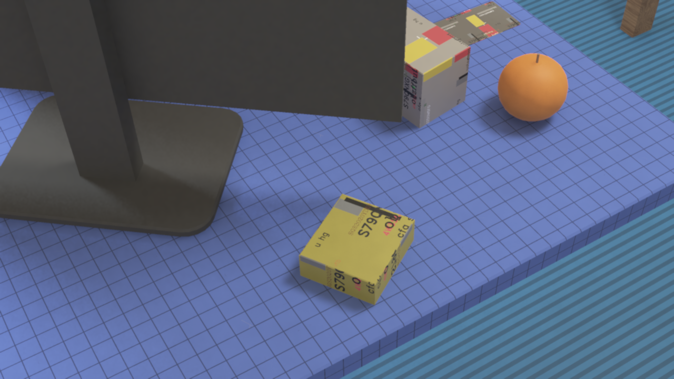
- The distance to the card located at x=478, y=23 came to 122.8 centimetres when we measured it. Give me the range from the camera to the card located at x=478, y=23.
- The card located at x=478, y=23 has a depth from the camera of 122.8 centimetres.
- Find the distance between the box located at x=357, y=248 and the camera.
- In camera coordinates, the box located at x=357, y=248 has a depth of 91.4 centimetres.
